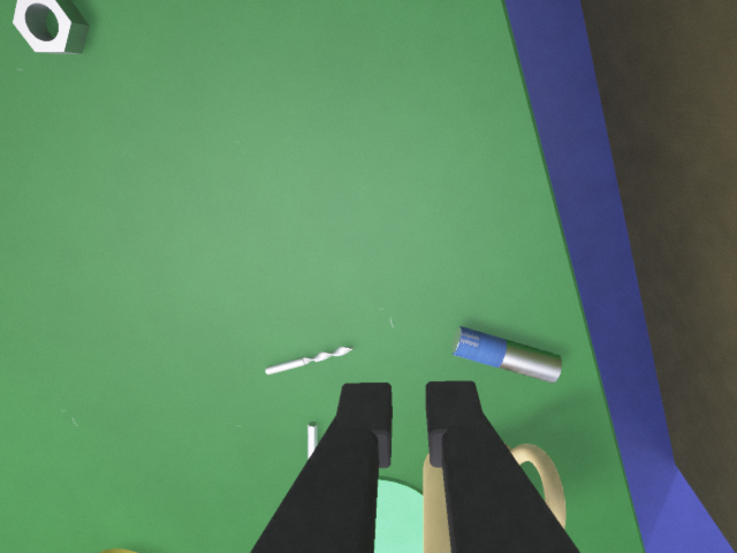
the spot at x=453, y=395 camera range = 4 in.
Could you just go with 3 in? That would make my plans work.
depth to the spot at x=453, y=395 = 4 in.
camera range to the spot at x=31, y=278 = 12 in.
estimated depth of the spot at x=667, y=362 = 44 in.
